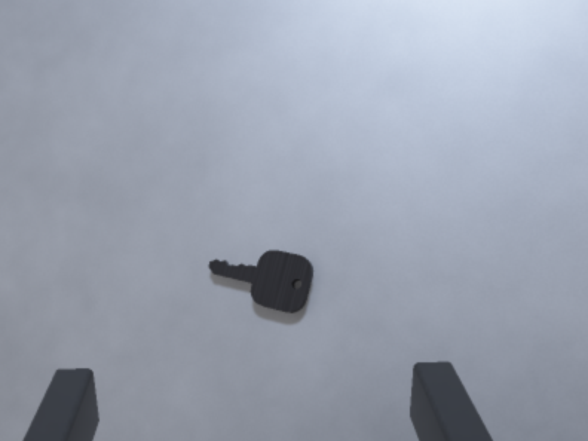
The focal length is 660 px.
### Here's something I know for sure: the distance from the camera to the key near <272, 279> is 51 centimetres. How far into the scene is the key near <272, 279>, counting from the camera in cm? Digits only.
51

